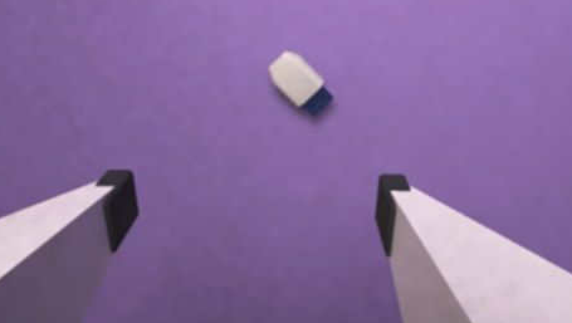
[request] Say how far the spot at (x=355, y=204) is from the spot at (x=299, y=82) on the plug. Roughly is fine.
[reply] Just about 8 cm.
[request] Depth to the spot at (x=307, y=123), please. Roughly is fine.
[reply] Close to 23 cm.
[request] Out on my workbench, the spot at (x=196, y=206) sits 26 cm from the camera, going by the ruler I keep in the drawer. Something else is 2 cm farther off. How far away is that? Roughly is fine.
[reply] That would be 28 cm.
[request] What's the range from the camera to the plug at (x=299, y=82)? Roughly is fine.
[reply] The camera is 22 cm from the plug at (x=299, y=82).
